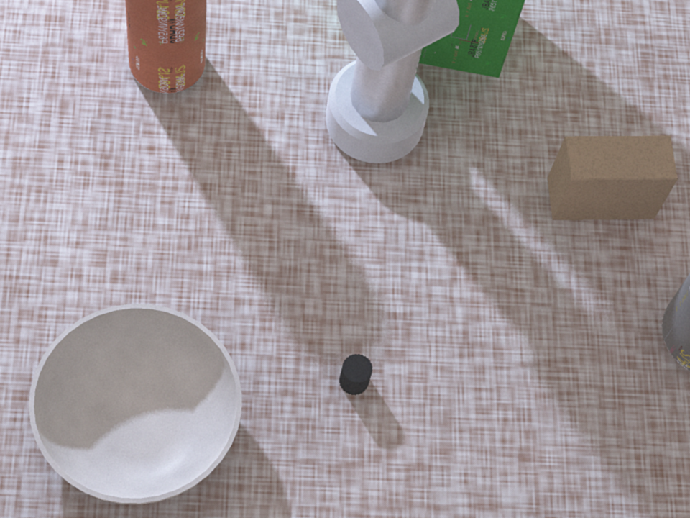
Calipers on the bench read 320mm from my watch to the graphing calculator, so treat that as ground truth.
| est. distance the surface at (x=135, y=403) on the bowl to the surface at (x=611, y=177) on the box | 341mm. |
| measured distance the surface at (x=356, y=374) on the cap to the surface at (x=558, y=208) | 187mm. |
